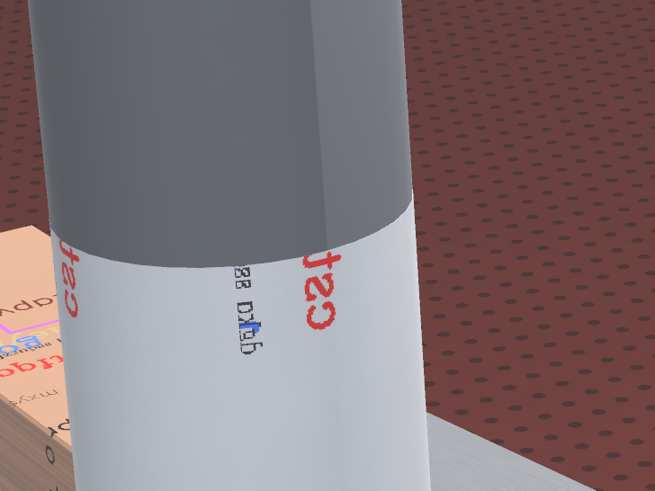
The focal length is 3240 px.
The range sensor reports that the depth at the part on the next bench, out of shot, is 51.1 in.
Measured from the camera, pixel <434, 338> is 128.4 in away.
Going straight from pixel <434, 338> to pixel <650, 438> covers 13.4 in.
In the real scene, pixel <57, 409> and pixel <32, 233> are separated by 5.8 in, point to point.
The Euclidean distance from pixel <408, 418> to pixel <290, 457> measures 1.5 in.
